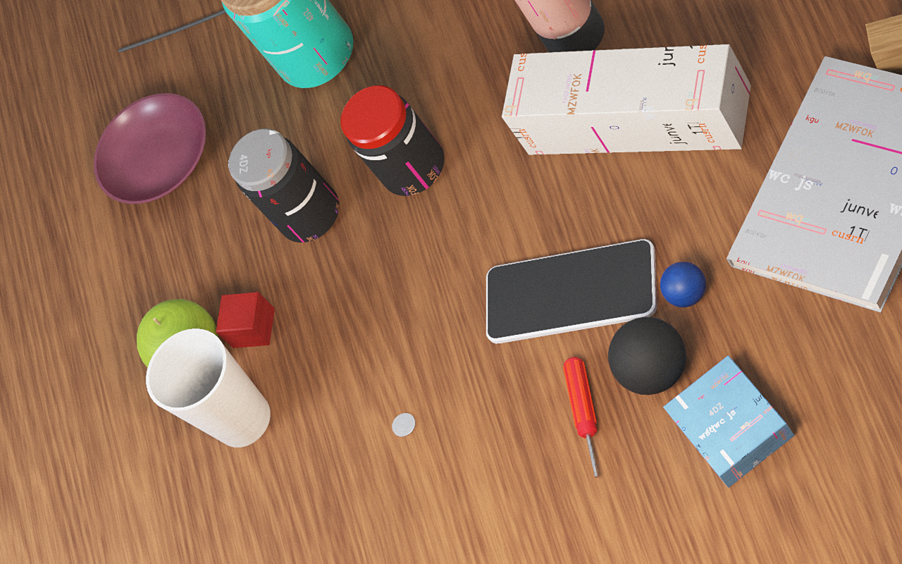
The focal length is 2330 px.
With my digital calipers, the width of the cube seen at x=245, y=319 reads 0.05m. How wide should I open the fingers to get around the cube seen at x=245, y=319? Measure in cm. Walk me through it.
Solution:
Real size = 5.0 cm (given)
No estimate is needed, so the answer is 5.0 cm.
